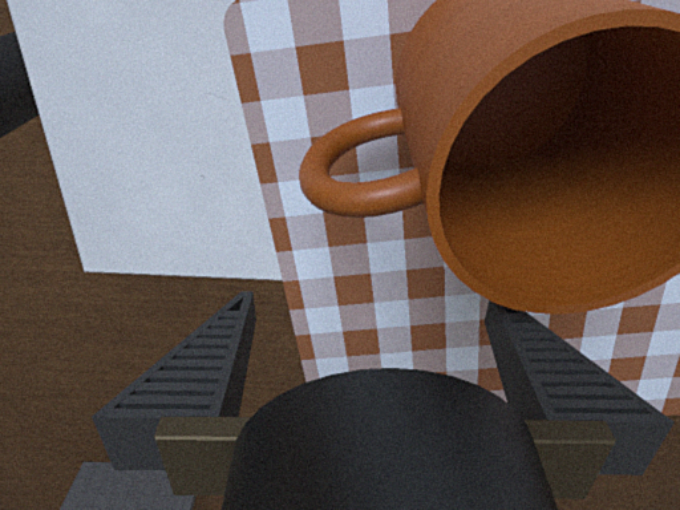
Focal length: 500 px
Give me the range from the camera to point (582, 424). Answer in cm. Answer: 11.2
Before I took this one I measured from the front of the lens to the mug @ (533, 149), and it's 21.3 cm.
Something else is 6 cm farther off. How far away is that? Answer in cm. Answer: 27.3
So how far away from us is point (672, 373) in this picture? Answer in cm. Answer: 28.8
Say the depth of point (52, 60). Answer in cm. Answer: 20.1
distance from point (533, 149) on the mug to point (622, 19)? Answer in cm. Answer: 11.7
